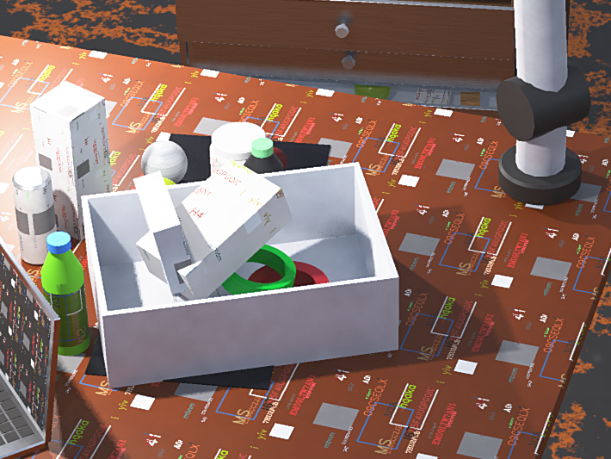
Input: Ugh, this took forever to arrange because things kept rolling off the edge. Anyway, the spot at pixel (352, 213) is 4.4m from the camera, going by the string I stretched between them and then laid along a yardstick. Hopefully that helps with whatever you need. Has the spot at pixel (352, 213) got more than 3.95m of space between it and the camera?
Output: yes
